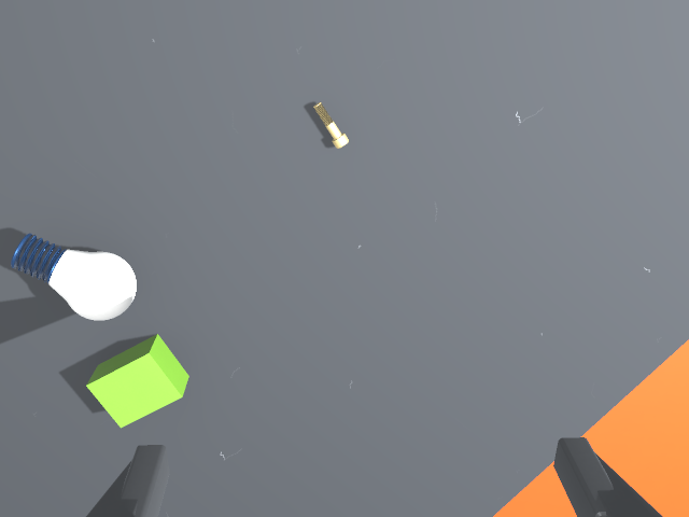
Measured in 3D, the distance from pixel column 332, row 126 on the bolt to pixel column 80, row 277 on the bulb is 121 mm.
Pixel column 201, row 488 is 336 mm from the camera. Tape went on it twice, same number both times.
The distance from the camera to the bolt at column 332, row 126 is 263 mm.
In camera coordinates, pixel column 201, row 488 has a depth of 336 mm.
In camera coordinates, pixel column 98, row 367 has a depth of 301 mm.
